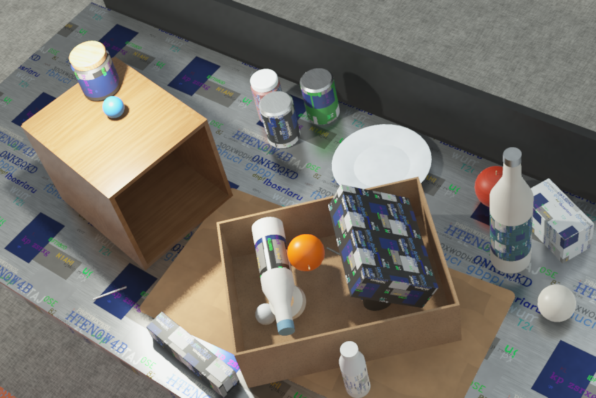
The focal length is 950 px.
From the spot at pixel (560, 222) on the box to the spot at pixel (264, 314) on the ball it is 0.58 m.
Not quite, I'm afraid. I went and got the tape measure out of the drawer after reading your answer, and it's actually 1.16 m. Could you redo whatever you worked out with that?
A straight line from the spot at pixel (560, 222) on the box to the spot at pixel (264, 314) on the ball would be 1.16 m long.
